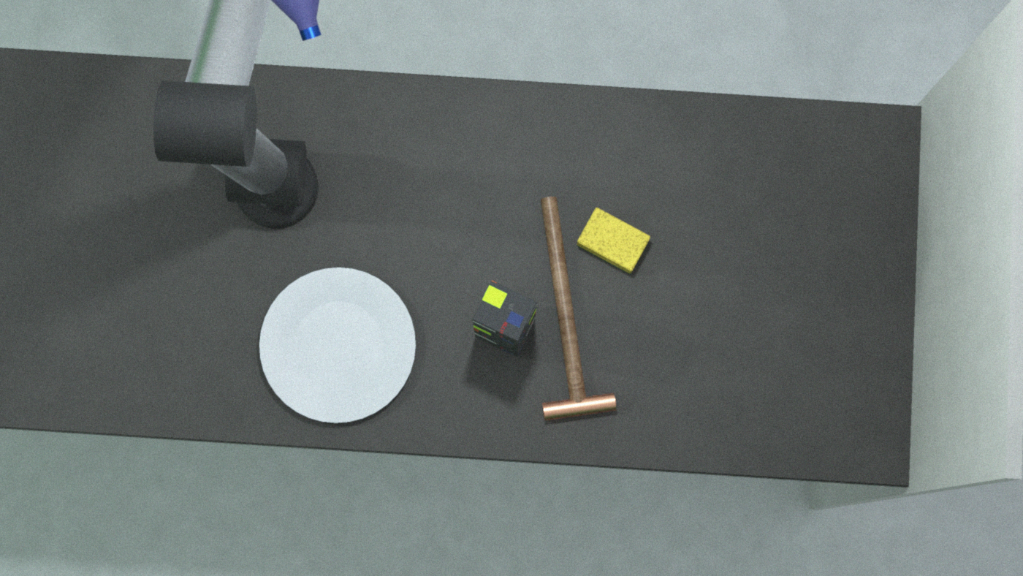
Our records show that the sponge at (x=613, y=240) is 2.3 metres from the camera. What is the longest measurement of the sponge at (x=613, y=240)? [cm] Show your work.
Depth = 230.0 cm (given)
Edge pixels: (585, 225), (640, 255)
Apparent size = √((640 - 585)² + (255 - 225)²) = 63 px
Focal length ≈ 1830 px
True size = depth · apparent size / focal length = 230.0 · 63 / 1830 = 7.9 cm
